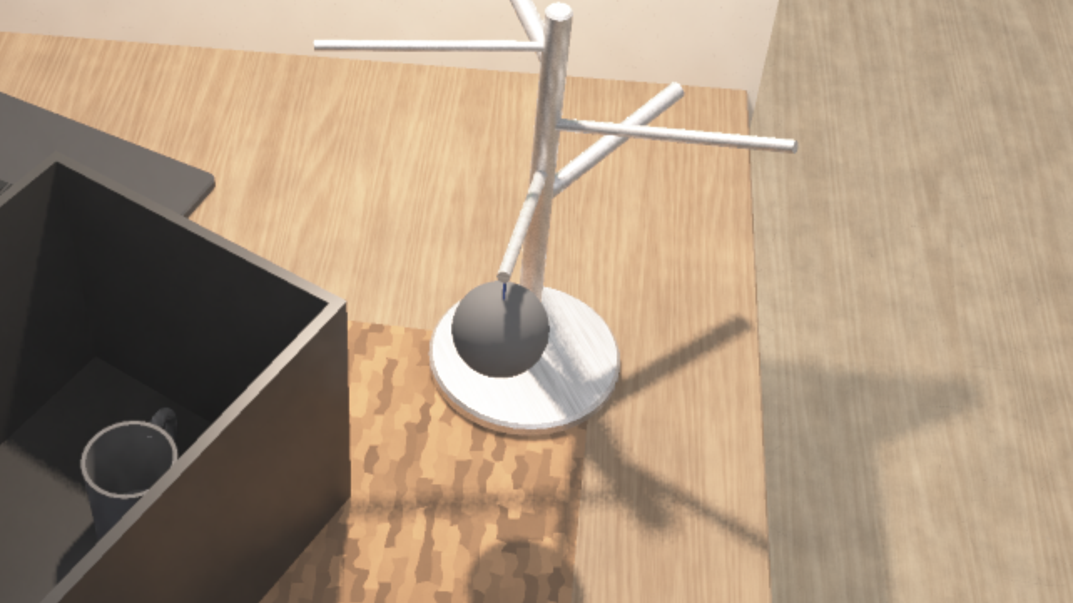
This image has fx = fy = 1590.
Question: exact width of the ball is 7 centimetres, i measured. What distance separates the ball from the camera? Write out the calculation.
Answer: True size ≈ 7.0 cm (from the question)
Endpoints: (466, 295), (533, 362)
Size in pixels = √((533 - 466)² + (362 - 295)²) = 95 px
Distance from the camera = focal length × true size / size in pixels = 1590 × 7.0 / 95 = 117.2 cm
